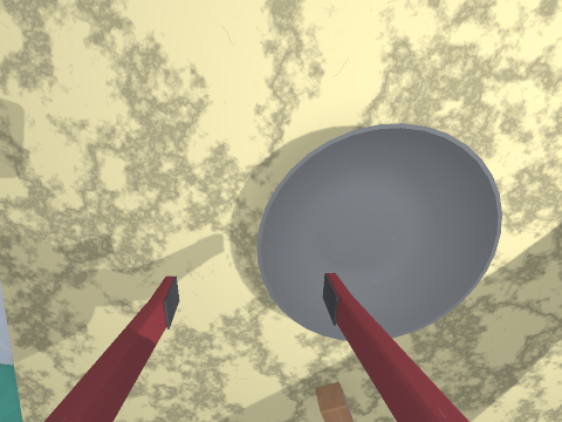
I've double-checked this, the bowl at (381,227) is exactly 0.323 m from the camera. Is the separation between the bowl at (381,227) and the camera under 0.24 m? no
